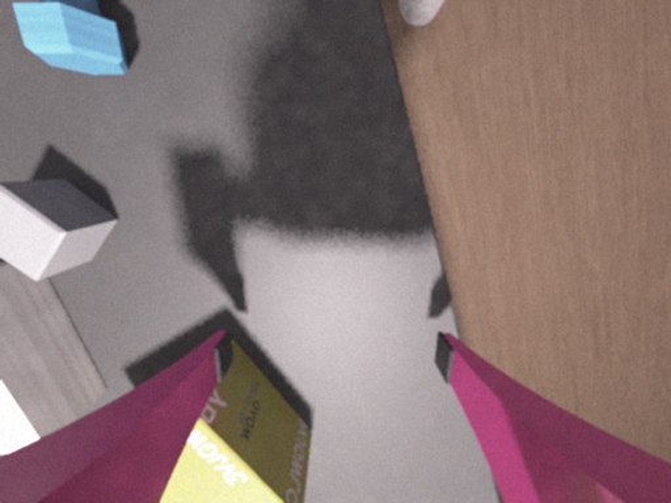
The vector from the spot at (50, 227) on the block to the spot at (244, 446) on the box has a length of 0.115 metres.
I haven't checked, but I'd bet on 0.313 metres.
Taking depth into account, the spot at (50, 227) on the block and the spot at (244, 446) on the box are 0.115 metres apart.
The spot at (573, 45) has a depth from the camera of 0.623 metres.
